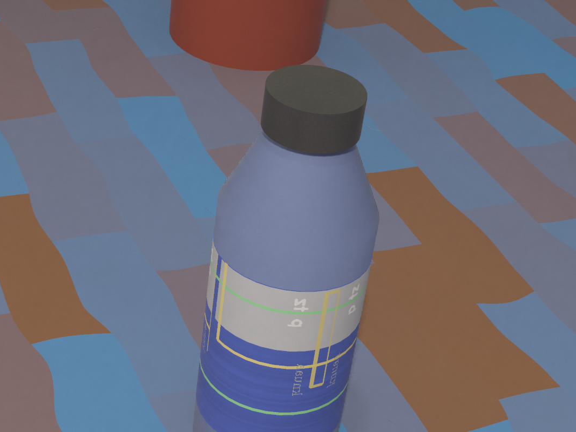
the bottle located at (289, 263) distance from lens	377 mm
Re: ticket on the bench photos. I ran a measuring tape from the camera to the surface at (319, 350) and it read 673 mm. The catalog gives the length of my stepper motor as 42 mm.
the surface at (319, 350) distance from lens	673 mm
